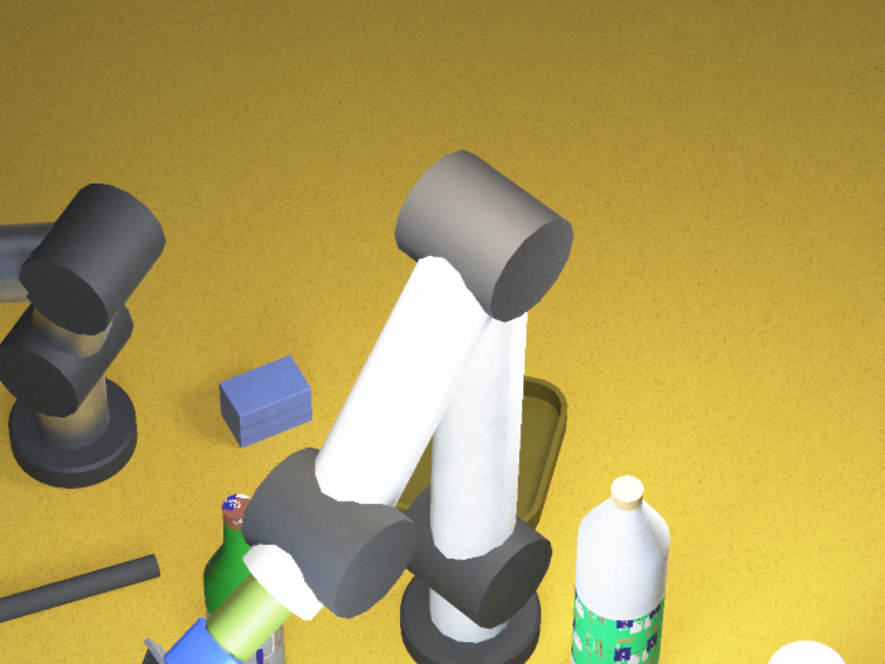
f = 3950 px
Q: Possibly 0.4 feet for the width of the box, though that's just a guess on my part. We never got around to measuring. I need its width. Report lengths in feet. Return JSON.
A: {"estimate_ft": 0.3}
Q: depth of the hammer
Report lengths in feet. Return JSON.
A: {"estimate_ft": 13.2}
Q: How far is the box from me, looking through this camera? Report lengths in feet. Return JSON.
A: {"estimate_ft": 13.5}
